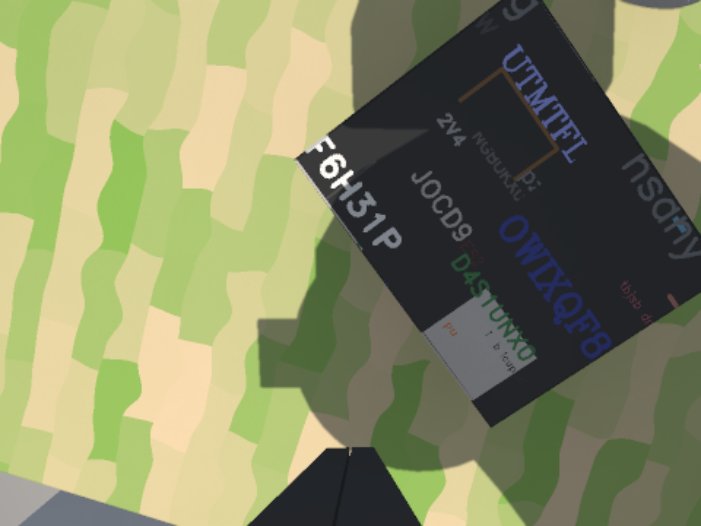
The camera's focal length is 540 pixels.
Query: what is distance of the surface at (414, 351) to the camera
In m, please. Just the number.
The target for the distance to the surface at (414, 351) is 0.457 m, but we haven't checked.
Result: 0.159
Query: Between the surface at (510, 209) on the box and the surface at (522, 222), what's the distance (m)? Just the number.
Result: 0.004
